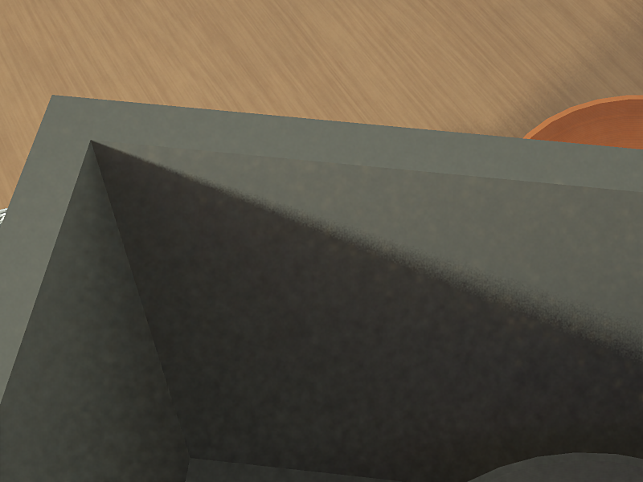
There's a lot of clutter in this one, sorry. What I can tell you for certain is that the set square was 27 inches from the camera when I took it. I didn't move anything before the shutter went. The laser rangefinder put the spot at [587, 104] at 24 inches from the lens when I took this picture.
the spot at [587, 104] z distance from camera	24 inches
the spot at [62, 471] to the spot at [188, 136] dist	4.6 inches
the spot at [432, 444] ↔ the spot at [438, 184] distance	8.9 inches
